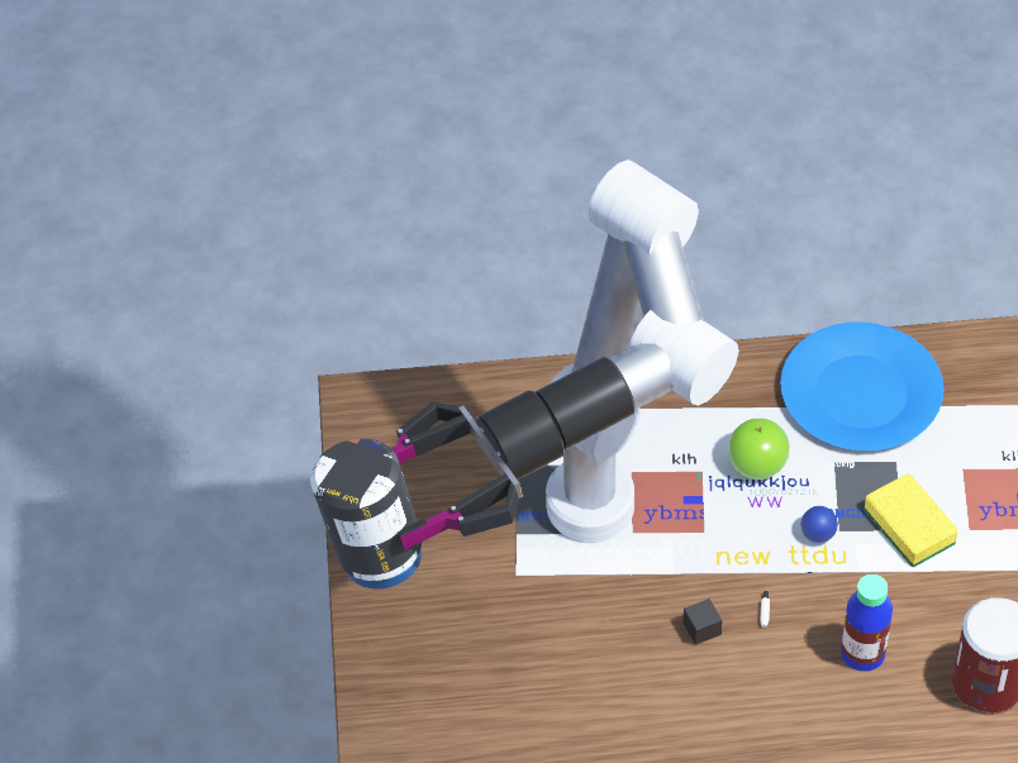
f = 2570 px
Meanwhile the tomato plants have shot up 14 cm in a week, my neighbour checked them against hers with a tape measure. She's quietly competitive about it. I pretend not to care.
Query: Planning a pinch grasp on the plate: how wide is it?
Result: 18 cm
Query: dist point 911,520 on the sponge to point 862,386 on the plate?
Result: 20 cm
